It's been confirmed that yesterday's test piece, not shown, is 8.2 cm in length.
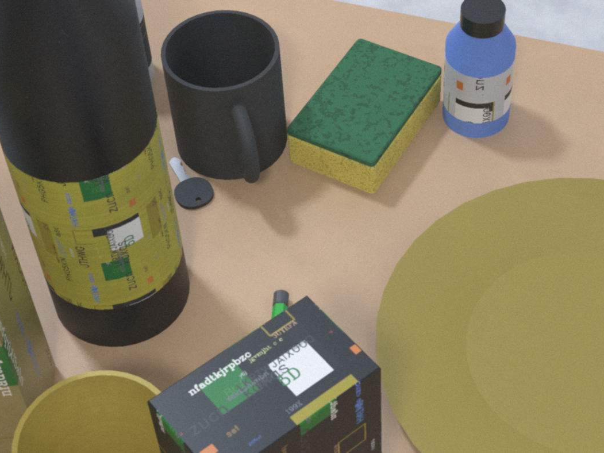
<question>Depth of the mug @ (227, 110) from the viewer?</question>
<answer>86 cm.</answer>
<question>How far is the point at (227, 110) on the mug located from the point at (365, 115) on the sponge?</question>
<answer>10 cm.</answer>
